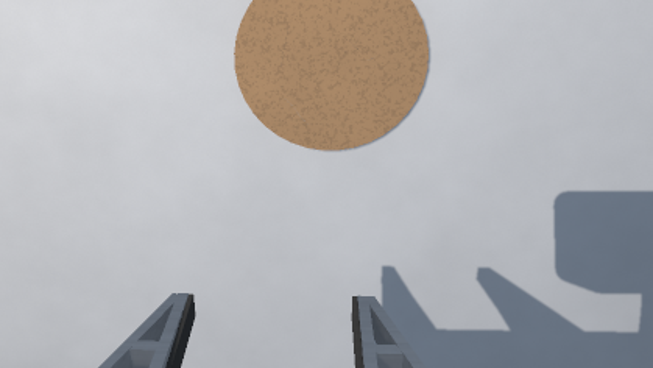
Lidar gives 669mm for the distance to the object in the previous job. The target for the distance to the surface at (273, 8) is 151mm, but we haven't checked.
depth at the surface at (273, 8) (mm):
280
